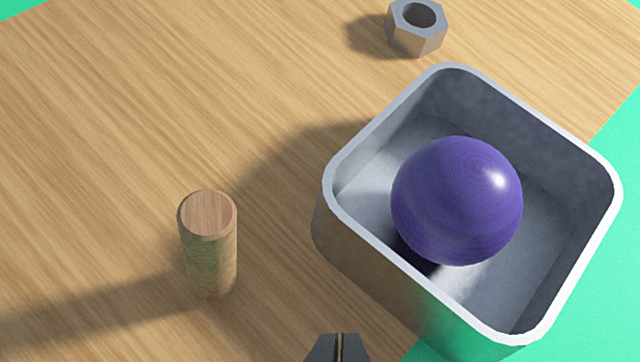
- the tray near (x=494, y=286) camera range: 10 inches.
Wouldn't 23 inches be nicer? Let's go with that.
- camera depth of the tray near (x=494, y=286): 10 inches.
